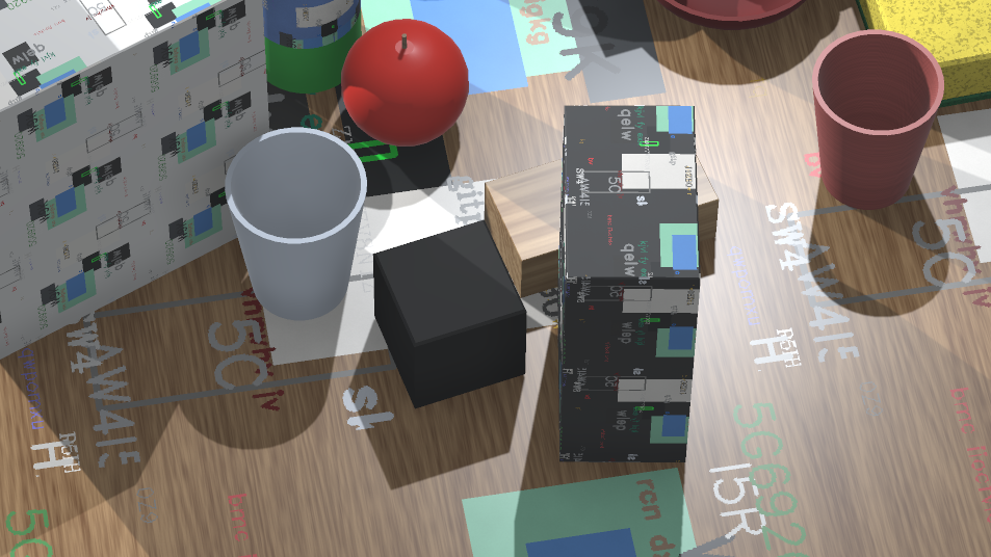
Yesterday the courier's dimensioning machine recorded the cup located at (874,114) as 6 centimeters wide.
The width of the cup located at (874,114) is 6 centimeters.
